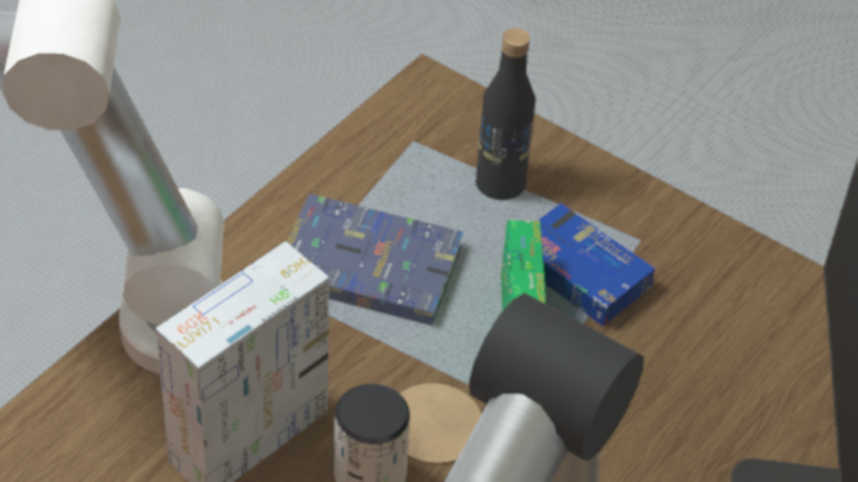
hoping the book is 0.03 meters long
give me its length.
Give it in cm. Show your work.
Distance ≈ 198.1 cm
Opposite edges: (289, 237), (448, 279)
Apparent span = √((448 − 289)² + (279 − 237)²) = 164 px
Focal length ≈ 1750 px
True span = distance × apparent span / focal length = 198.1 × 164 / 1750 = 18.6 cm
